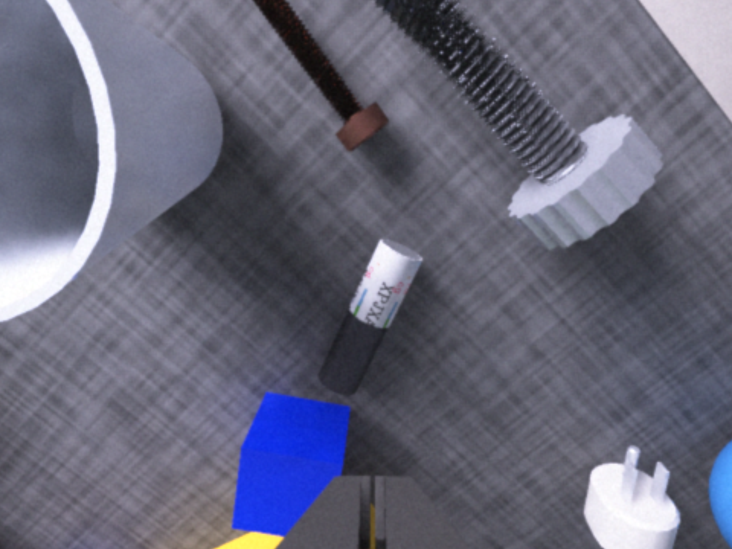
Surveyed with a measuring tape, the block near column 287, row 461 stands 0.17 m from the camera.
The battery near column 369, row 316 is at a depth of 0.173 m.
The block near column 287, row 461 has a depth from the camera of 0.17 m.
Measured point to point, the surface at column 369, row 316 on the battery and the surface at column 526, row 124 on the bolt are 0.084 m apart.
